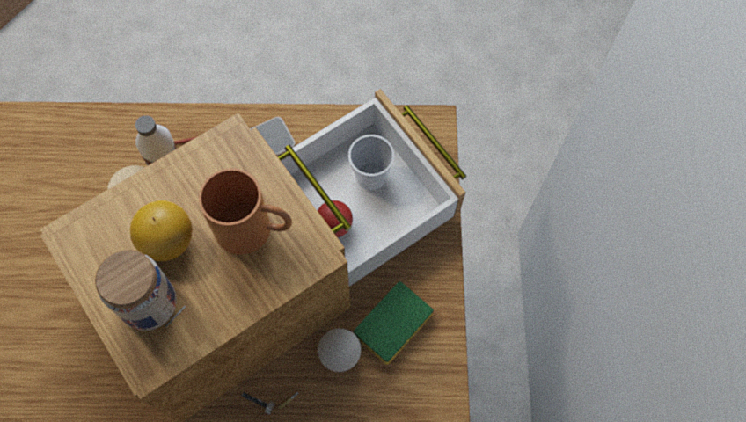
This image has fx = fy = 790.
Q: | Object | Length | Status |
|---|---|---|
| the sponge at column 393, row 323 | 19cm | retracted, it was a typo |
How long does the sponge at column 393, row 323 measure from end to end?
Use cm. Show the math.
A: Distance ≈ 125.2 cm
Edges: (369, 349), (417, 295)
Span in pixels = √((417 - 369)² + (349 - 295)²) = 72 px
Physical span = distance × span in pixels / focal length = 125.2 × 72 / 790 = 11.4 cm
